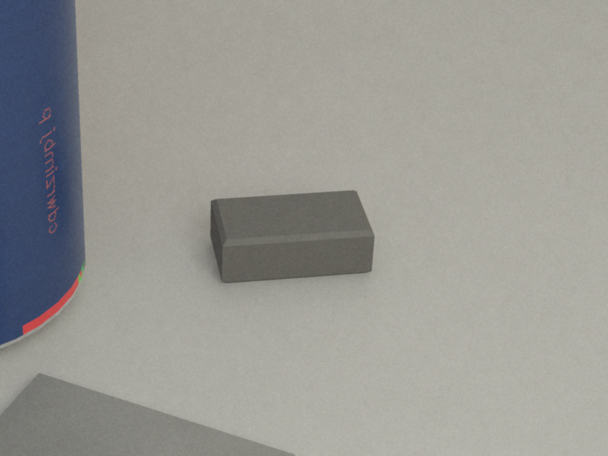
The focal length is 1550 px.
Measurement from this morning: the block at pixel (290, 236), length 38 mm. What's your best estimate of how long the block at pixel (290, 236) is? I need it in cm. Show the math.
Actual size ~ 3.8 cm (your figure)
Answer: 3.8 cm
